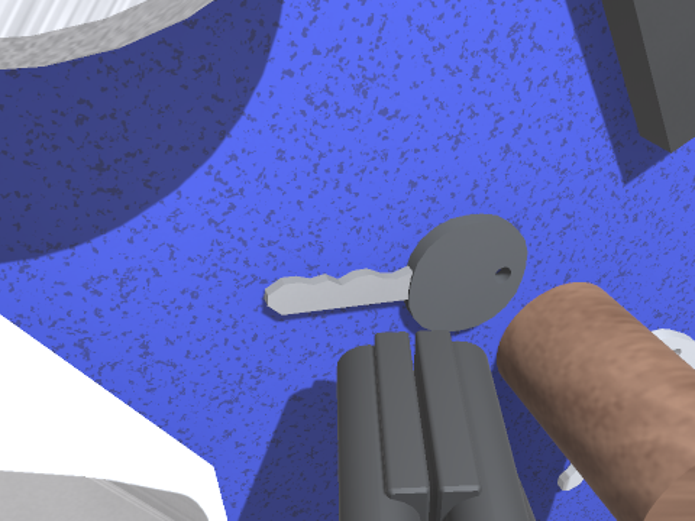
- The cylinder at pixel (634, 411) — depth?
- 12.9 cm
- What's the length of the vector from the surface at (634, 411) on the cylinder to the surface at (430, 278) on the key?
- 4.5 cm
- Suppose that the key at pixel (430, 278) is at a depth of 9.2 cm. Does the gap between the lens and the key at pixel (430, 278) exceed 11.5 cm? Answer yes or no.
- no
